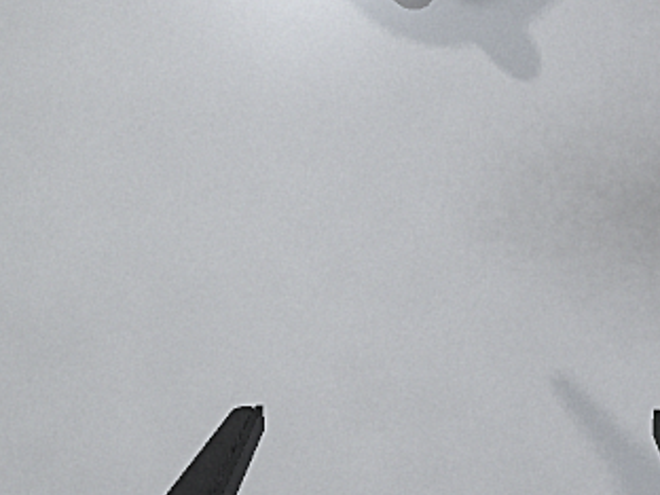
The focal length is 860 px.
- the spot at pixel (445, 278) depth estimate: 31.8 centimetres
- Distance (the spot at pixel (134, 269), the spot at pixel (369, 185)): 9.6 centimetres
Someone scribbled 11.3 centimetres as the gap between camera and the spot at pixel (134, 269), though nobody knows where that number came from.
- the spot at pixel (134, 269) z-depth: 34 centimetres
